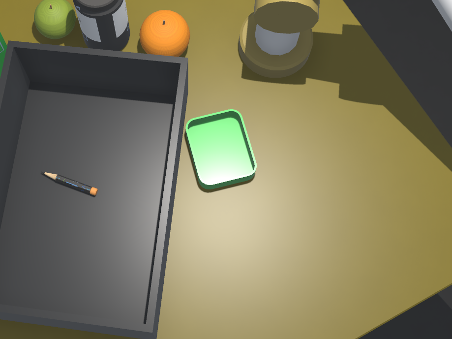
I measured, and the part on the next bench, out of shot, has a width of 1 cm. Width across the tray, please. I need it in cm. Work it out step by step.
Distance: about 110.0 cm
Endpoints: (192, 157), (249, 141)
Size in pixels = sqrt((249 - 192)^2 + (157 - 141)^2) = 59 px
Focal length: about 730 px
True size = distance * size in pixels / focal length = 110.0 * 59 / 730 = 8.9 cm
